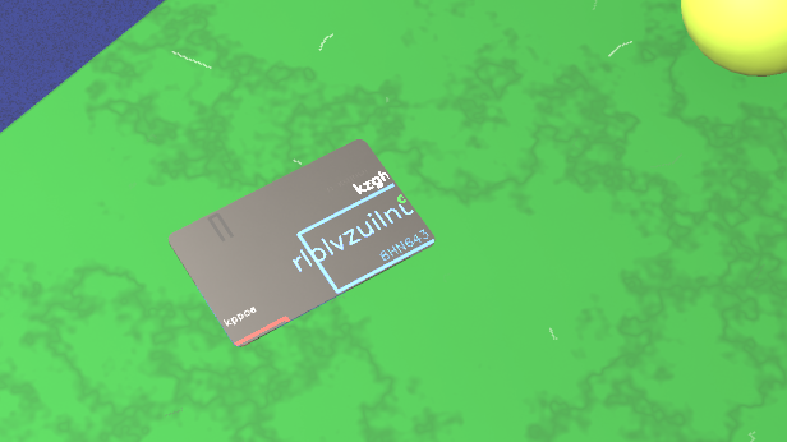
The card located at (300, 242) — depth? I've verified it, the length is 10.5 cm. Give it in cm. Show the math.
Actual span ≈ 10.5 cm, as given
Endpoints: (201, 293), (398, 187)
Span in the image = sqrt((398 - 201)^2 + (293 - 187)^2) = 224 px
Focal length ≈ 1710 px
Depth = focal length * actual span / span in the image = 1710 * 10.5 / 224 = 80.2 cm
